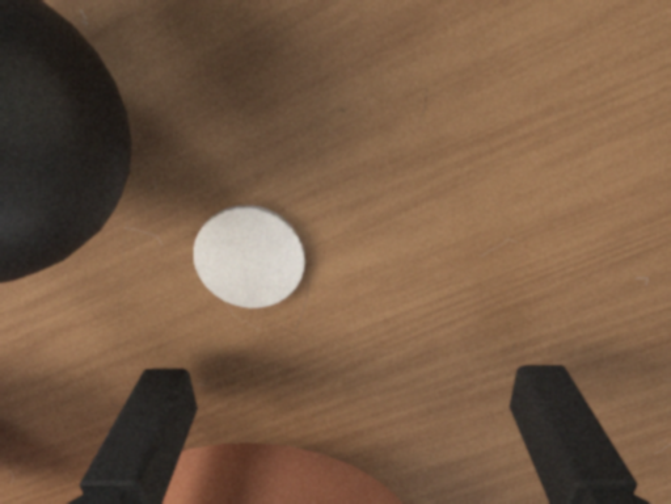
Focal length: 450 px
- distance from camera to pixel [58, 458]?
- 11.9 cm
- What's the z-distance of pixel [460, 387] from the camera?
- 10.9 cm
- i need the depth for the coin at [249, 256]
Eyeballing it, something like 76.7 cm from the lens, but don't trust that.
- 9.2 cm
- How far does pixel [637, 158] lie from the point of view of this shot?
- 8.6 cm
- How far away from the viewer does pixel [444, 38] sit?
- 7.7 cm
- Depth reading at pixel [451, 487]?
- 12.3 cm
